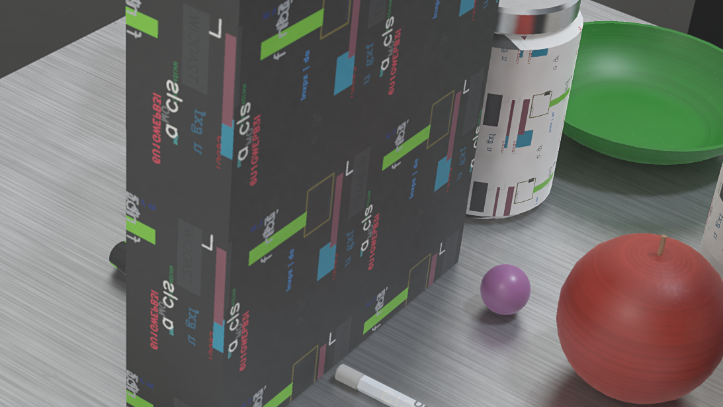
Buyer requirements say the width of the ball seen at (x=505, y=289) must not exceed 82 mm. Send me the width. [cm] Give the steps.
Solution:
Depth ≈ 77.1 cm
Opposite edges: (480, 289), (530, 289)
Size in pixels = 530 - 480 = 50 px
Focal length ≈ 1550 px
Actual size = depth · size in pixels / focal length = 77.1 · 50 / 1550 = 2.5 cm
